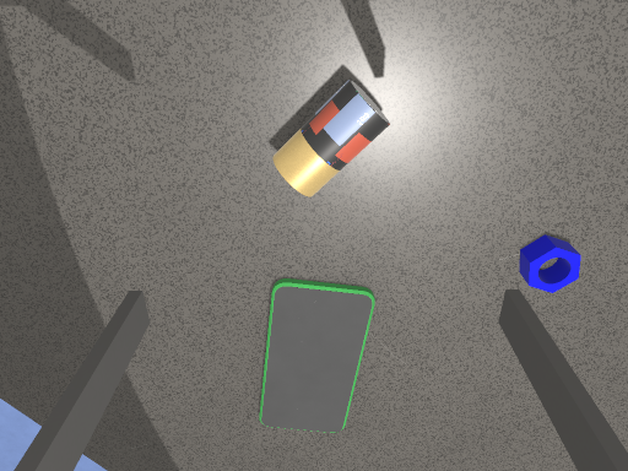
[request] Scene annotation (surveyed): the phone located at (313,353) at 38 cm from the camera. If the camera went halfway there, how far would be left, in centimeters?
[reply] 19 centimetres.
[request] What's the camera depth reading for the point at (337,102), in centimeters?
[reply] 25.9 centimetres.
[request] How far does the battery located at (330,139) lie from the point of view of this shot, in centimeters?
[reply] 26.2 centimetres.
